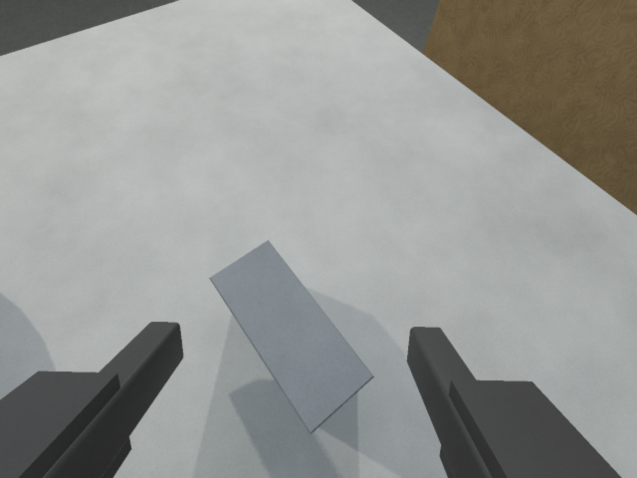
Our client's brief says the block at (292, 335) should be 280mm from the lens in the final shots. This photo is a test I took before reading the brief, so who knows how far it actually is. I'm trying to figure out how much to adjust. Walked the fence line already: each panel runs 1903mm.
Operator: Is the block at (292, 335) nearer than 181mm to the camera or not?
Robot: yes
